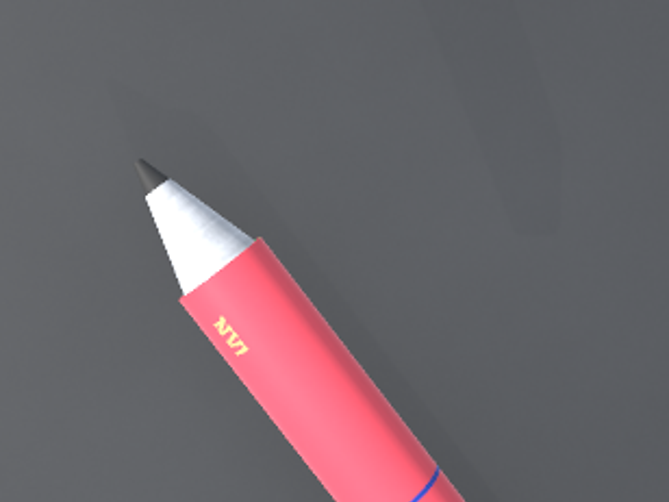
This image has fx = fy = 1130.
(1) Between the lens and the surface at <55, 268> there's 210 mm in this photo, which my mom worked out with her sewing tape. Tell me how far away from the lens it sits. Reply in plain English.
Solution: The z-distance from the camera to the surface at <55, 268> is 210 mm.
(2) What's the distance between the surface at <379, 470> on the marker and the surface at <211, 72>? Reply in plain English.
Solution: Taking depth into account, the surface at <379, 470> on the marker and the surface at <211, 72> are 77 mm apart.
